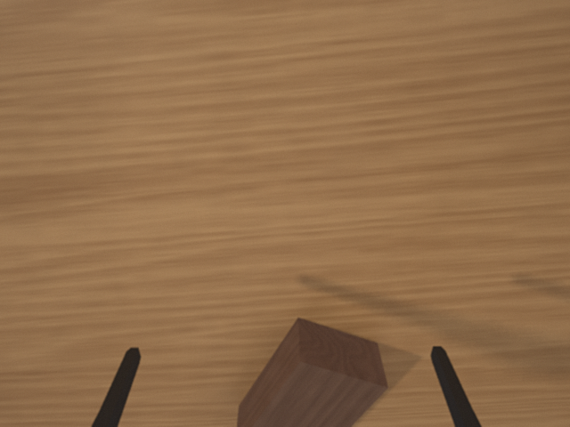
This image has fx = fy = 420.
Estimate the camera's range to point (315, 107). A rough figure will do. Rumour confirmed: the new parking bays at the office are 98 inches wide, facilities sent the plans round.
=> Roughly 5 inches from the viewpoint.
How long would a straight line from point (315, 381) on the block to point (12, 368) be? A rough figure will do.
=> Straight line: 6 inches.
